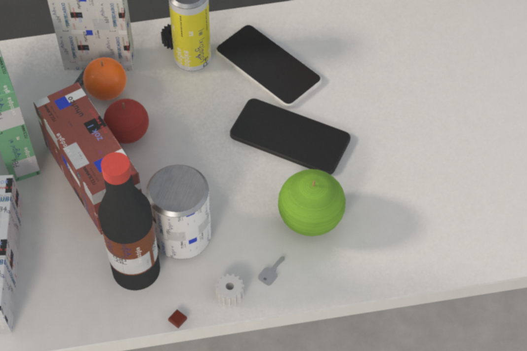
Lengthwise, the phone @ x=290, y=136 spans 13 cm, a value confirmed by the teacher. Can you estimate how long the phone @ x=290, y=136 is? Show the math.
Physical size = 13.0 cm (your figure)
There's nothing to calculate: the length is 13.0 cm.
